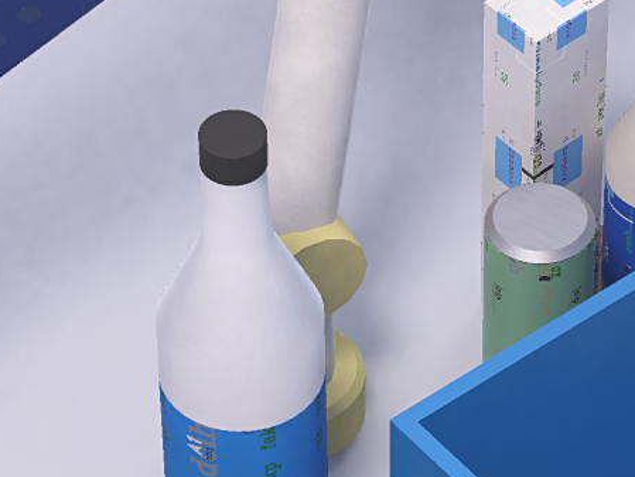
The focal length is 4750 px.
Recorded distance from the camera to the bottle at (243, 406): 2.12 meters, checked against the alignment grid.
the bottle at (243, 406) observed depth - 2.12 meters
